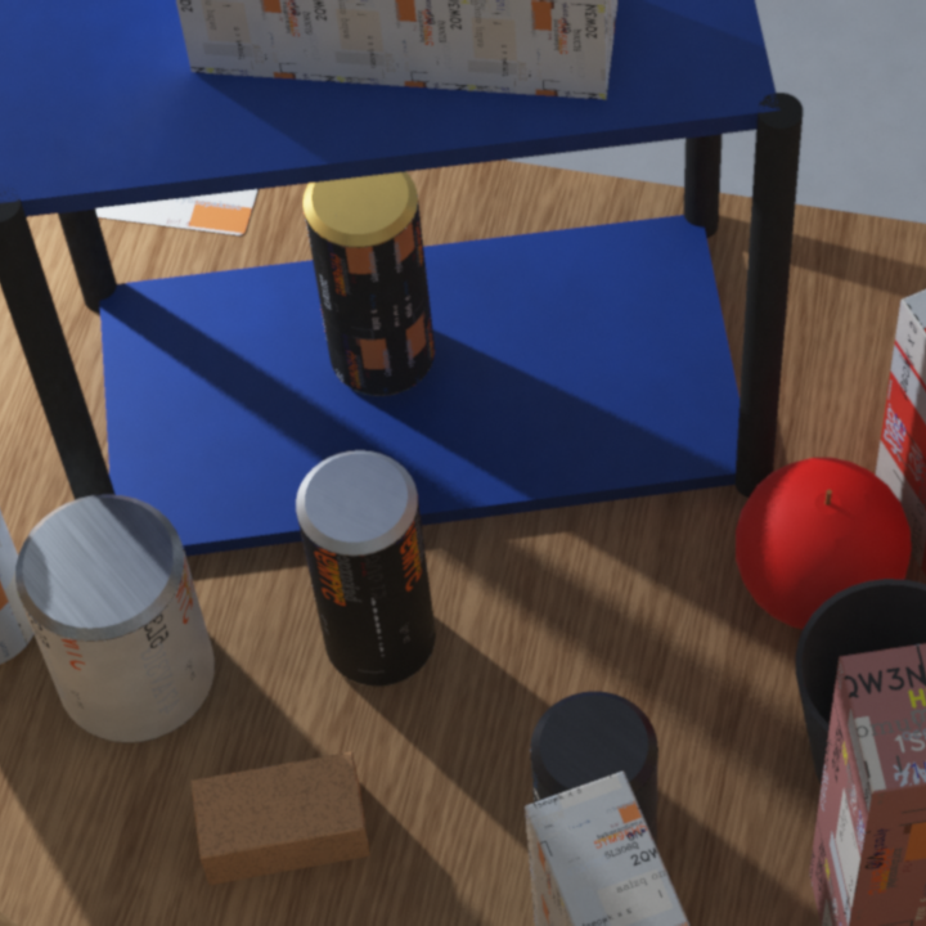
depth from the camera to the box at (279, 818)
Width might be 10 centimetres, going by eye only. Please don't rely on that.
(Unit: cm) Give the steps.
Real size: about 4.7 cm
Opposite edges: (270, 767), (288, 870)
Size in the image = sqrt((288 - 270)^2 + (870 - 767)^2) = 105 px
Focal length: about 2690 px
Depth = focal length * real size / size in the image = 2690 * 4.7 / 105 = 120.4 cm
